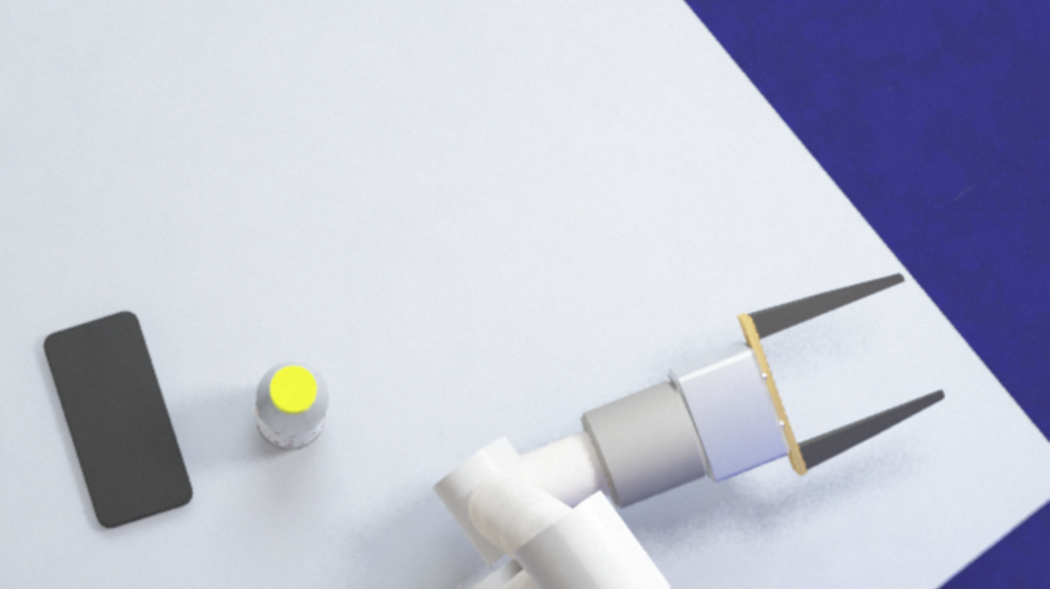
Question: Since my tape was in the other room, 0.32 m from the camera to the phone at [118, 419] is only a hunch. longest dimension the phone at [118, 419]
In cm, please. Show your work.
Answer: Distance ≈ 162.3 cm
Edge pixels: (87, 321), (148, 516)
Size in the image = sqrt((148 - 87)^2 + (516 - 321)^2) = 204 px
Focal length ≈ 2380 px
Actual size = distance * size in the image / focal length = 162.3 * 204 / 2380 = 13.9 cm
